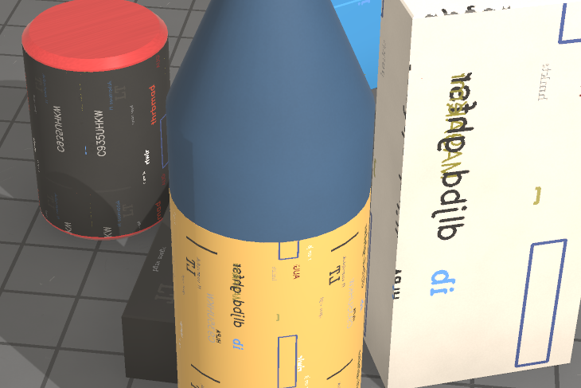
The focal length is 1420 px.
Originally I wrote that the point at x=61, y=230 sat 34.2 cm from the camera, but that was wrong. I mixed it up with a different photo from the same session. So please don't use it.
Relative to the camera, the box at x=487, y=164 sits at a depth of 60 cm.
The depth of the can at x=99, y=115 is 71 cm.
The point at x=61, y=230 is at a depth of 75.7 cm.
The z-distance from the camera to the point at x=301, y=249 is 50.9 cm.
